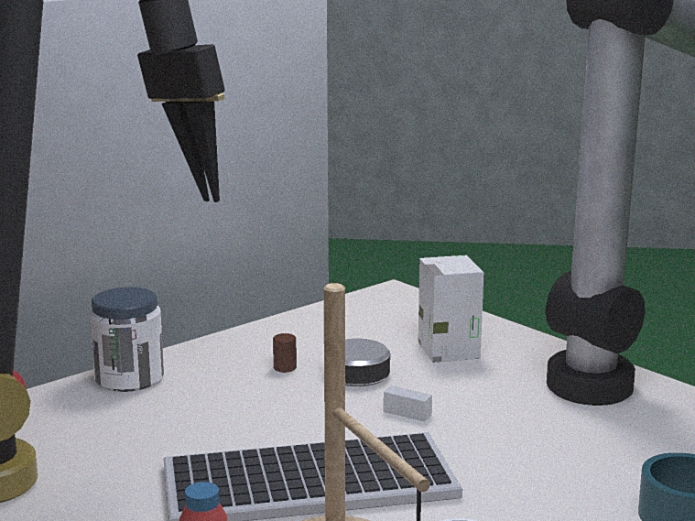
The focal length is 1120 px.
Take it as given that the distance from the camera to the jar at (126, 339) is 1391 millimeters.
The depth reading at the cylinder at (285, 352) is 1465 millimeters.
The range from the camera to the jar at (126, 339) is 1391 millimeters.
